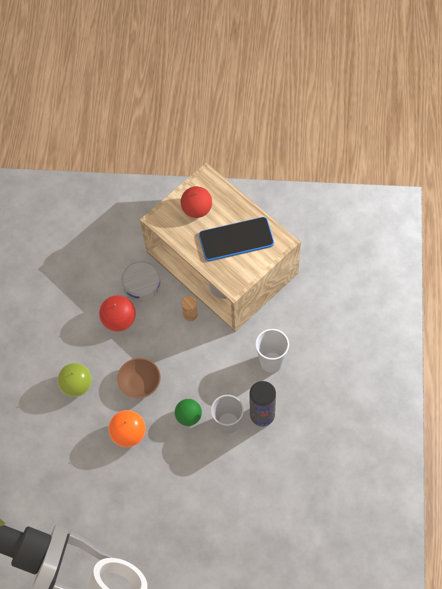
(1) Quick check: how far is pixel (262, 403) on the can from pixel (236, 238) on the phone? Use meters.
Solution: It's about 0.36m.
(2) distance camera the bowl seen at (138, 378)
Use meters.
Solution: Depth: 2.39m.
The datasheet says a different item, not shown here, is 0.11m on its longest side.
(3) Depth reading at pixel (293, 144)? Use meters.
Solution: About 3.56m.
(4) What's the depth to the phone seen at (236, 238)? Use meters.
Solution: Looks like 2.35m.
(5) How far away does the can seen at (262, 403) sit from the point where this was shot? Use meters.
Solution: Estimated at 2.22m.
